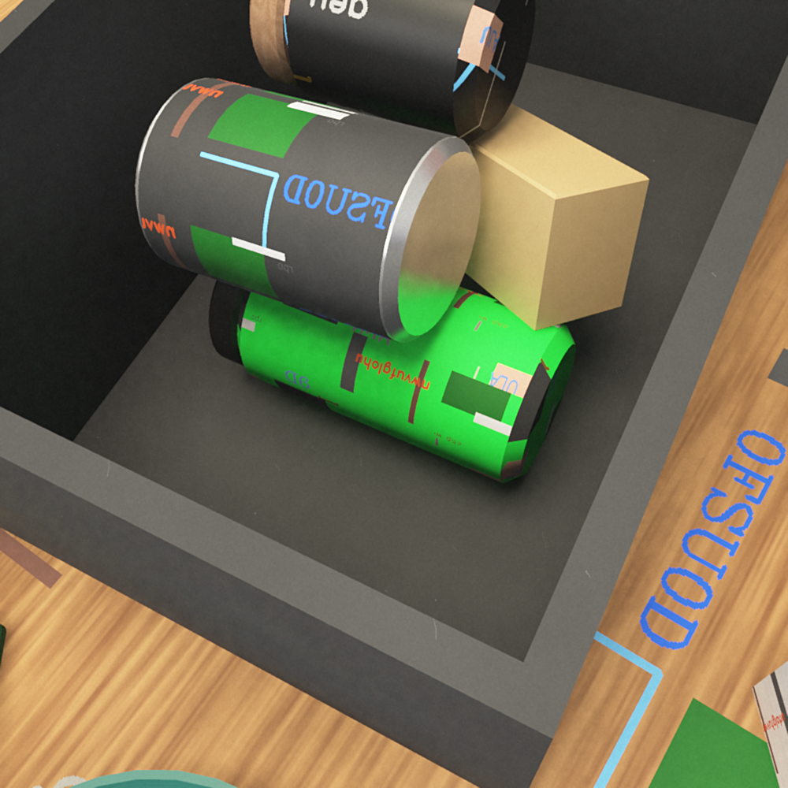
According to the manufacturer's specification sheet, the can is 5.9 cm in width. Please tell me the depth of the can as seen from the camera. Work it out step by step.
Actual span ~ 5.9 cm (as stated)
Endpoints: (281, 302), (329, 106)
Span in pixels = sqrt((329 - 281)**2 + (302 - 106)**2) = 202 px
Focal length ~ 870 px
Distance = focal length * actual span / span in pixels = 870 * 5.9 / 202 = 25.4 cm
